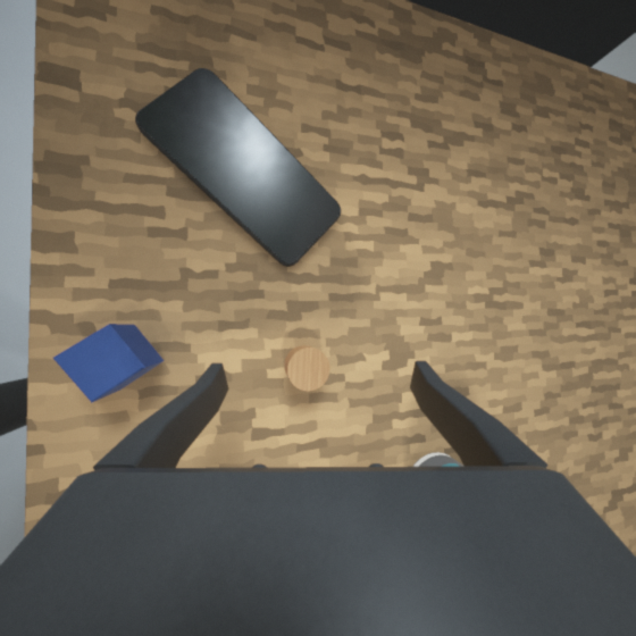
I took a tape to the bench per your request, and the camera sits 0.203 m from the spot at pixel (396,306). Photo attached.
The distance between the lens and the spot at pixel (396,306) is 0.203 m.
